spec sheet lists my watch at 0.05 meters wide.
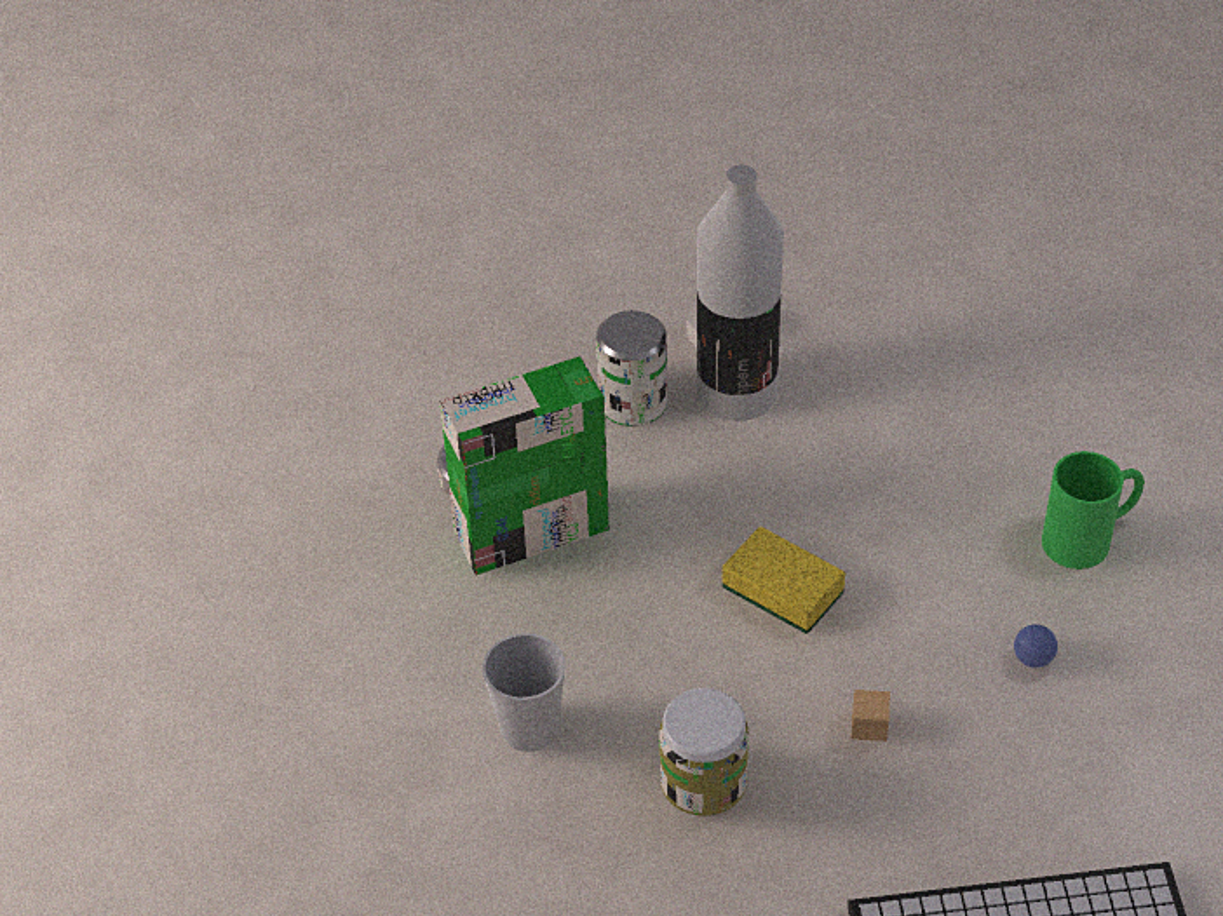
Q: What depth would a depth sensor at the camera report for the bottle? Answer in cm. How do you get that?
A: Real span ~ 8.6 cm
Endpoints: (697, 293), (781, 293)
Span in pixels = 781 - 697 = 84 px
Focal length ~ 2370 px
Distance from the camera = focal length * real span / span in pixels = 2370 * 8.6 / 84 = 242.6 cm
